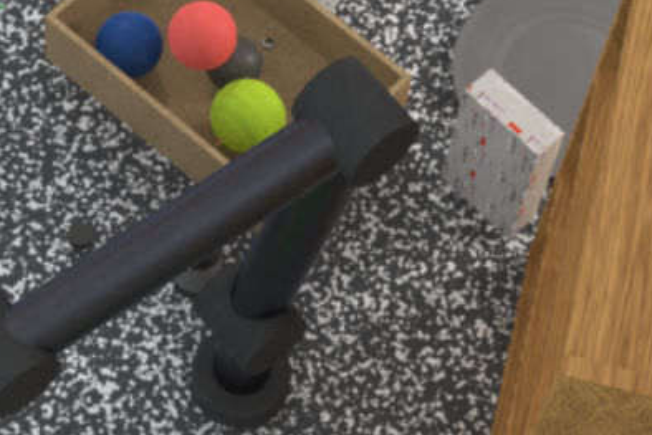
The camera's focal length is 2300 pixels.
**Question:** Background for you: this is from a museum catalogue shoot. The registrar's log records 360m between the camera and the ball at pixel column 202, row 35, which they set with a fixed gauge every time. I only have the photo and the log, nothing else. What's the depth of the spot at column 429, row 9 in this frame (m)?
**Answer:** 2.36m

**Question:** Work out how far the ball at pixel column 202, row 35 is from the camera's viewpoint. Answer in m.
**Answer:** Roughly 2.18m. The 360m figure must have the wrong number or unit.

